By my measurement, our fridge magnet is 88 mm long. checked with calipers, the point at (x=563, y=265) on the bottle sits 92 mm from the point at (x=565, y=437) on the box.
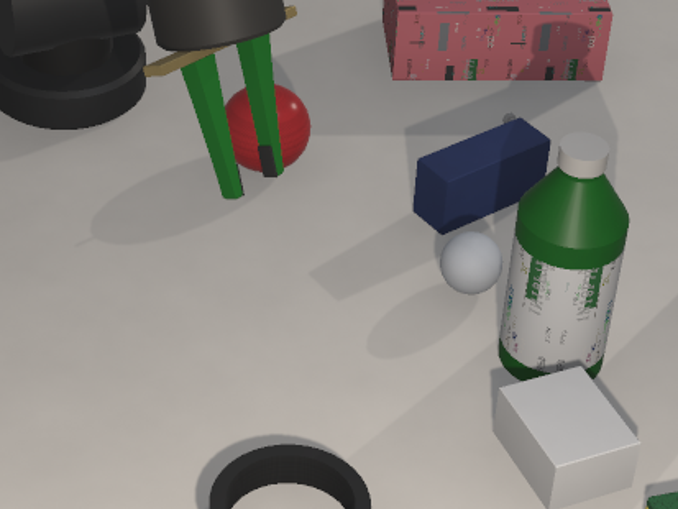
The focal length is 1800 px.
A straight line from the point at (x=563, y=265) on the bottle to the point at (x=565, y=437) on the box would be 92 mm long.
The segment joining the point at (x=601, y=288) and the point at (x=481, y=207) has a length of 169 mm.
